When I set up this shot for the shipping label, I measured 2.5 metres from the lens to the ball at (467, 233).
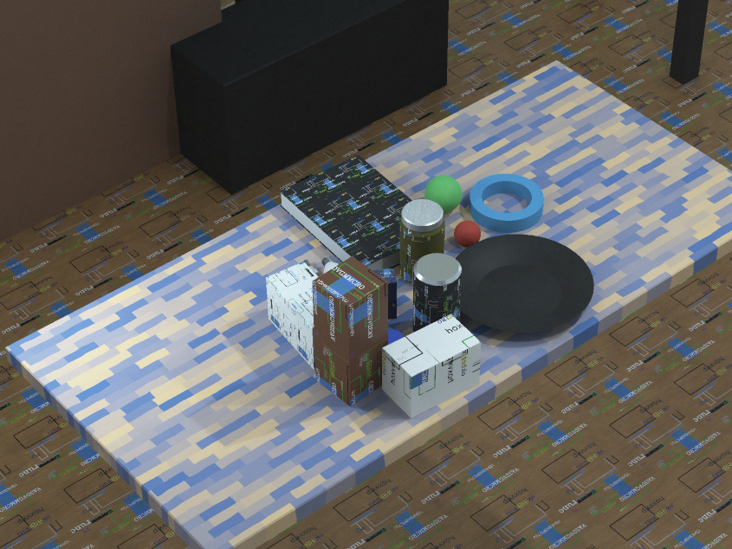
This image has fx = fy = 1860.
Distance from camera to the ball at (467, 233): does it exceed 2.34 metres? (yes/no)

Yes

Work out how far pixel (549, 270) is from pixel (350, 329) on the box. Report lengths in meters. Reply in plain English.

0.38 metres

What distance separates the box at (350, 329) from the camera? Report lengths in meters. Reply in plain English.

Depth: 2.22 metres.

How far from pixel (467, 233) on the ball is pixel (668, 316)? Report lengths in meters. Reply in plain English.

I get 1.26 metres.

